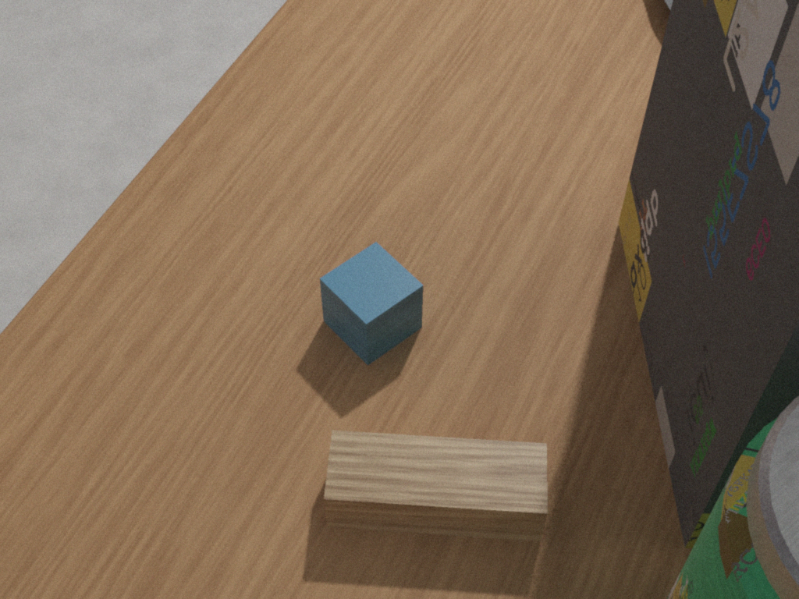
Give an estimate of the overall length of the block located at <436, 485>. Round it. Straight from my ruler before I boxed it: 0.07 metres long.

0.07 metres

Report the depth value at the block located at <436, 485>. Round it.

0.35 metres

